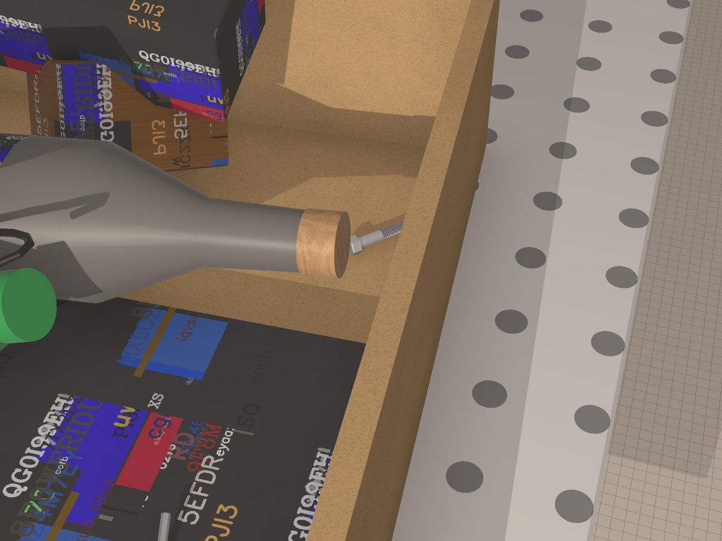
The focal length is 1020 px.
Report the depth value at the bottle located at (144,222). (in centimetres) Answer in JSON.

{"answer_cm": 44.4}

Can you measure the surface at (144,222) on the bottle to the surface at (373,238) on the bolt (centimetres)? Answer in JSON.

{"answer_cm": 14.7}

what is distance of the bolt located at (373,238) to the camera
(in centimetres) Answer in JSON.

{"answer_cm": 55.1}

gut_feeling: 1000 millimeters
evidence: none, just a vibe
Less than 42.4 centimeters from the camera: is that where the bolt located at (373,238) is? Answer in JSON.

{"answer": false}

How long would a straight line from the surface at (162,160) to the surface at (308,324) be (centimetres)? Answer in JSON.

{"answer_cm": 12.1}

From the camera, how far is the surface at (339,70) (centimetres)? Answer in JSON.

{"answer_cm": 59.3}

